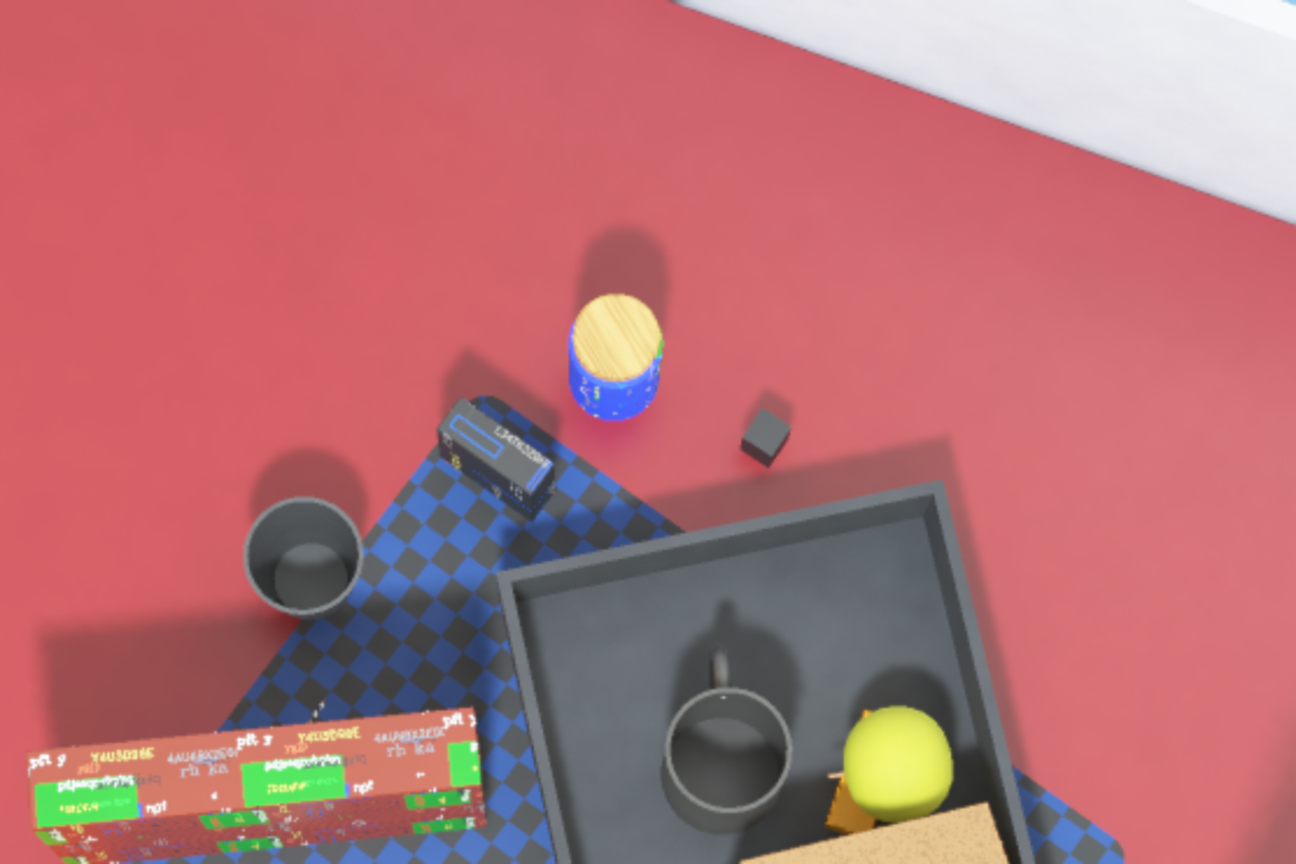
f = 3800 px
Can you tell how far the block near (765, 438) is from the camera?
254cm.

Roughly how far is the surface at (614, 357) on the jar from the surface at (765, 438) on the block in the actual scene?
About 13cm apart.

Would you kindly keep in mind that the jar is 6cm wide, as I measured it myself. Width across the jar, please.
According to the information above, 6cm.

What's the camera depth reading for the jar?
Depth: 251cm.

